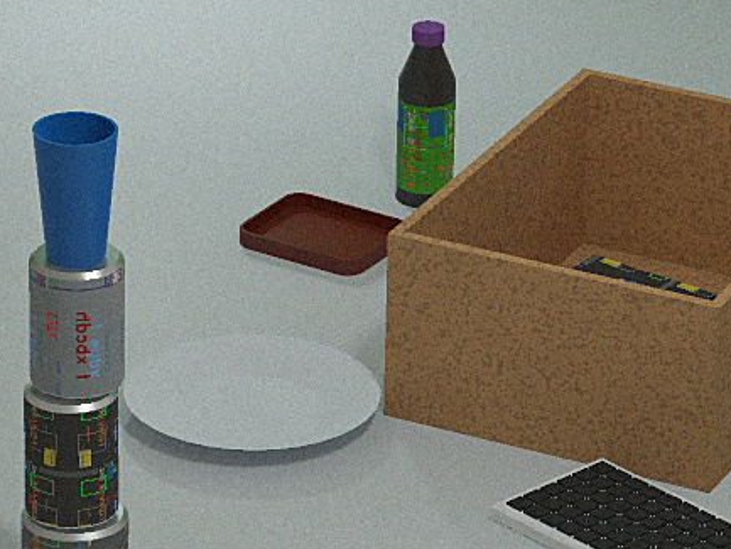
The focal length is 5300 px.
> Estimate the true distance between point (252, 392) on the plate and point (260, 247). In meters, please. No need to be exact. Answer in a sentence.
The vector from point (252, 392) on the plate to point (260, 247) has a length of 0.3m.
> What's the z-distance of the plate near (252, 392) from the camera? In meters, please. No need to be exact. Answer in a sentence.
The depth of the plate near (252, 392) is 4.5m.
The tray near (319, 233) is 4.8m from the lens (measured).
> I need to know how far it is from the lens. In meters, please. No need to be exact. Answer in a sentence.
The depth of the tray near (319, 233) is 4.8m.
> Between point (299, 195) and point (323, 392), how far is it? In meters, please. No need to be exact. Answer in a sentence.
Going straight from point (323, 392) to point (299, 195) covers 0.4m.
